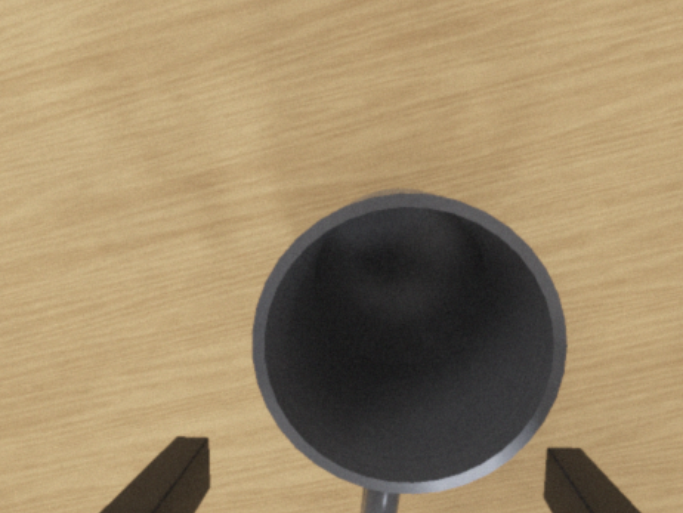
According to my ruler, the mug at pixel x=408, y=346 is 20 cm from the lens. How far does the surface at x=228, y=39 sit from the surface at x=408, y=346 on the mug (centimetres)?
In the real scene, the surface at x=408, y=346 on the mug and the surface at x=228, y=39 are separated by 13.9 cm, point to point.
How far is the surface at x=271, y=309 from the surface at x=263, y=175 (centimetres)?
Straight-line distance, the surface at x=271, y=309 to the surface at x=263, y=175: 9.1 cm.
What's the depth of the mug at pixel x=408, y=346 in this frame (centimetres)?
In camera coordinates, the mug at pixel x=408, y=346 has a depth of 20 cm.
